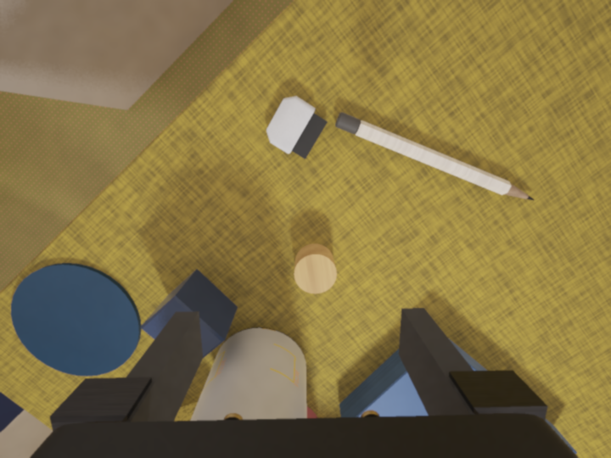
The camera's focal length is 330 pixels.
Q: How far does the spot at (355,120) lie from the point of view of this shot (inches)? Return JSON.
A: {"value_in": 8.4}
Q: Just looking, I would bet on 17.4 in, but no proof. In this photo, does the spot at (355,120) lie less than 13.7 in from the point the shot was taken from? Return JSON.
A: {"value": true}
